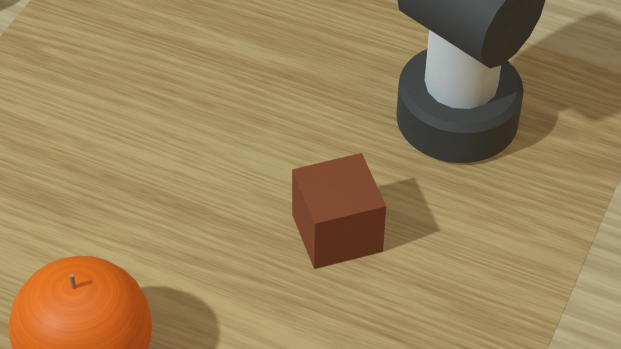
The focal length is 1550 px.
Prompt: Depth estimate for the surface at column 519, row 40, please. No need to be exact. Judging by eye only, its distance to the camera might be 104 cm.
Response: ~89 cm

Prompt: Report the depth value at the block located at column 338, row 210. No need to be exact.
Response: ~86 cm

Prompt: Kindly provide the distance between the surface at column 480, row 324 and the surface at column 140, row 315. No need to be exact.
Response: ~19 cm

